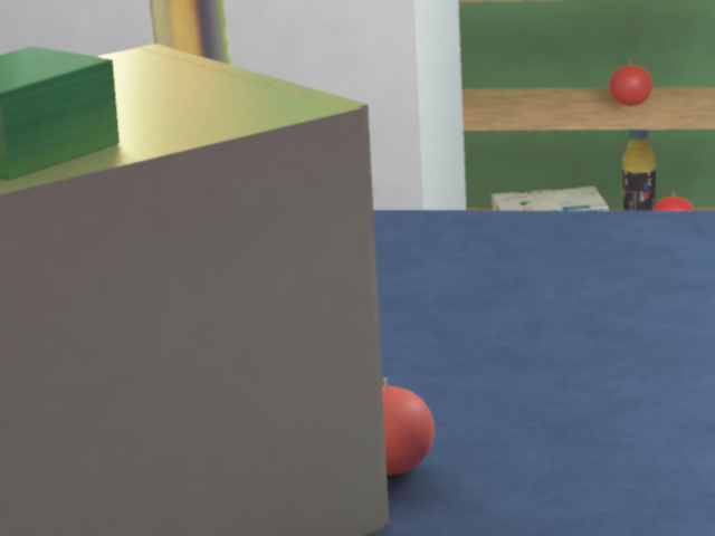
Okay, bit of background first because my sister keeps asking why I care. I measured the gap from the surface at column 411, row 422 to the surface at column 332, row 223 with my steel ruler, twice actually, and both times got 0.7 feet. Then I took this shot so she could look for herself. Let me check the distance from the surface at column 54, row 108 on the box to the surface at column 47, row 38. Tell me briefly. It comes to 5.2 feet.
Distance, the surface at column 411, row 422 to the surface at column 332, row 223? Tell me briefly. 0.7 feet
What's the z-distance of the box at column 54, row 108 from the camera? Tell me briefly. The depth is 5.2 feet.
